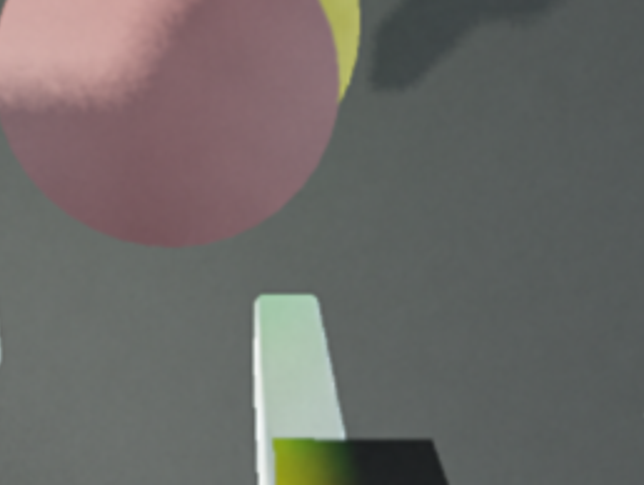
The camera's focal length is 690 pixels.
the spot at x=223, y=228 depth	6.3 cm
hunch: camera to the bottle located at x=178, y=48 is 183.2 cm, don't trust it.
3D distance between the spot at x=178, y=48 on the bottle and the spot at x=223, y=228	1.7 cm
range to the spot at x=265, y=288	21.6 cm
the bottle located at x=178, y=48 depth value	5.6 cm
